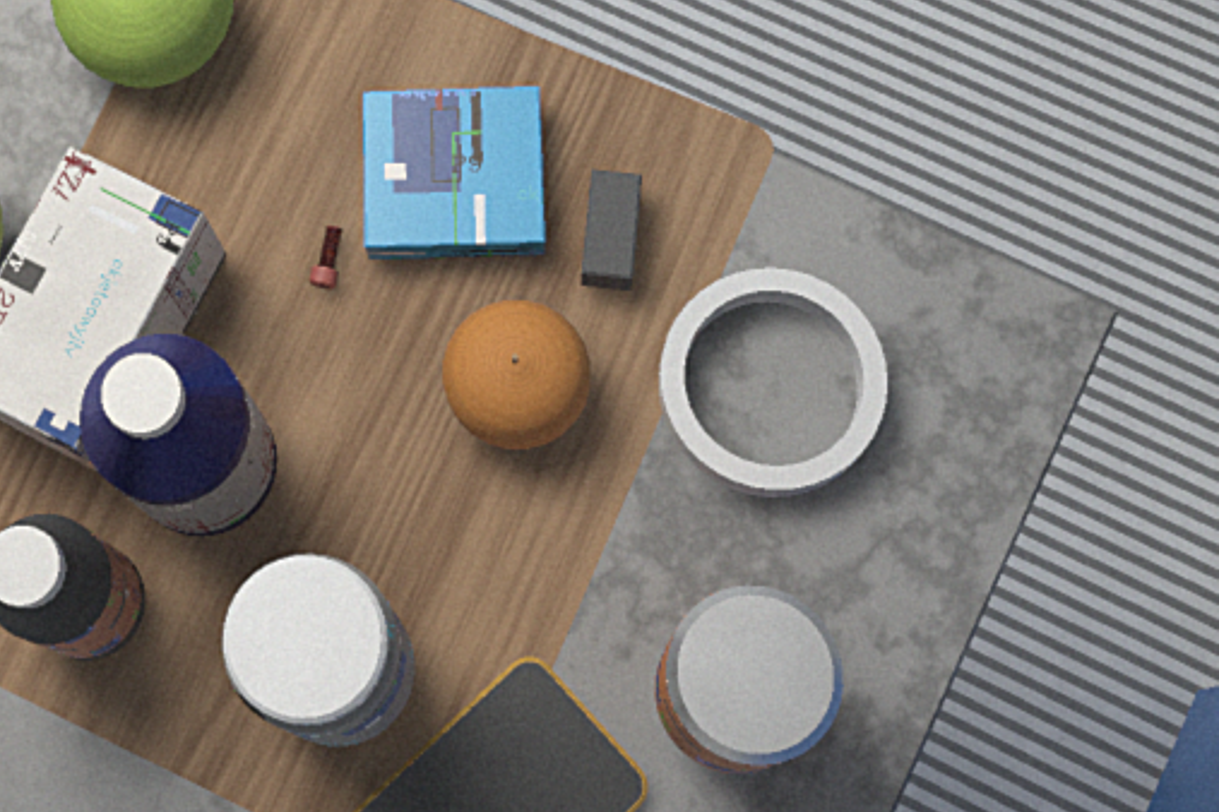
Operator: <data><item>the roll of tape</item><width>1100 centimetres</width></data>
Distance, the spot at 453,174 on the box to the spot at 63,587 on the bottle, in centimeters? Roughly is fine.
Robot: 26 centimetres
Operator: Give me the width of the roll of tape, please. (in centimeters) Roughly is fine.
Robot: Roughly 10 centimetres. The 1100 centimetres figure must have the wrong number or unit.
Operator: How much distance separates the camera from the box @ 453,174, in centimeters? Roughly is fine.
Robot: 109 centimetres
